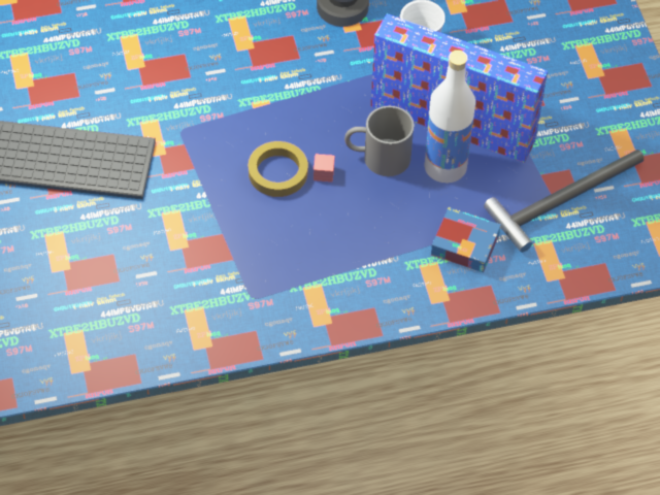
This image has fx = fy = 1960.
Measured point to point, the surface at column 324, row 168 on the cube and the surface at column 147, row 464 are 0.77 meters apart.
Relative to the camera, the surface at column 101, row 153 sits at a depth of 3.48 meters.
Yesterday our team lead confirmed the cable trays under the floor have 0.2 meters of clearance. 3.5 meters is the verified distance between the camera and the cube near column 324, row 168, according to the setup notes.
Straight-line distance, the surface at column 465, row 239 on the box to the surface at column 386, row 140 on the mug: 0.27 meters.
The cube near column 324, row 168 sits 3.5 meters from the camera.
